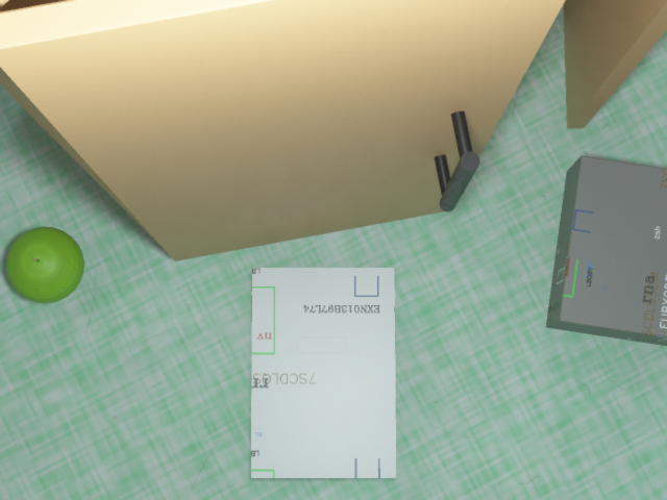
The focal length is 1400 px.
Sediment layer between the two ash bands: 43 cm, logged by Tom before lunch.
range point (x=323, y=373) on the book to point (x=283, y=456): 7.4 cm.
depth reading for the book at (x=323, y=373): 113.6 cm.
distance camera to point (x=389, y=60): 64.2 cm.
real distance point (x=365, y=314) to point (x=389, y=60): 52 cm.
